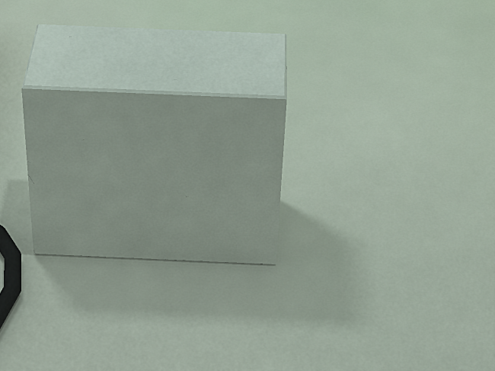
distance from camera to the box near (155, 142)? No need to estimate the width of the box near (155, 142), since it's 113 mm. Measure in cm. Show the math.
Actual span ≈ 11.3 cm (your figure)
Edge pixels: (25, 139), (283, 149)
Span in the image = √((283 - 25)² + (149 - 139)²) = 258 px
Focal length ≈ 1460 px
Depth = focal length · actual span / span in the image = 1460 · 11.3 / 258 = 63.9 cm
